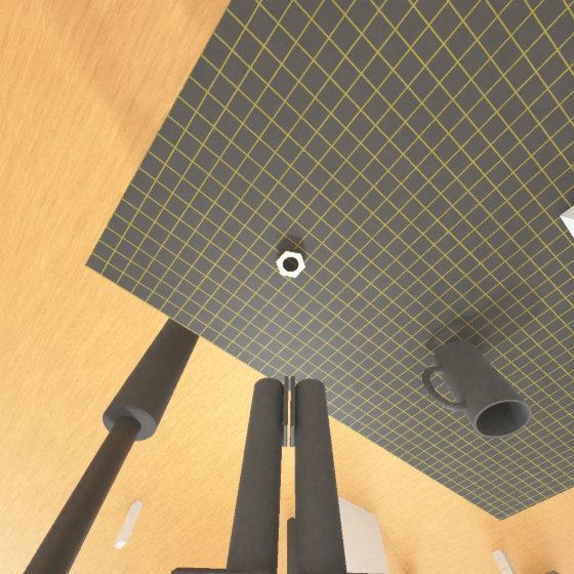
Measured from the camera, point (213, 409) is 1599 mm away.
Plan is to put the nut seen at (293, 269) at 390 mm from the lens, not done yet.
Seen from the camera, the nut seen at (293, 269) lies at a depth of 378 mm.
